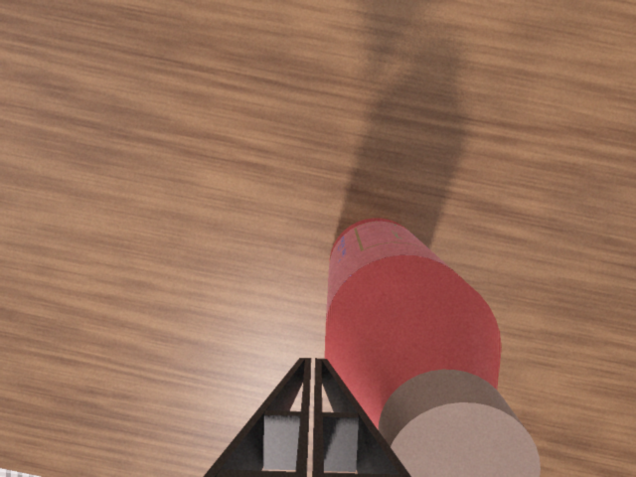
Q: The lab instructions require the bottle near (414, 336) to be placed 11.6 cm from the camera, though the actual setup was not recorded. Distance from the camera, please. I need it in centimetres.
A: 10.6
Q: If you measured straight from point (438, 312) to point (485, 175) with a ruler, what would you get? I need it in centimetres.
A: 15.5
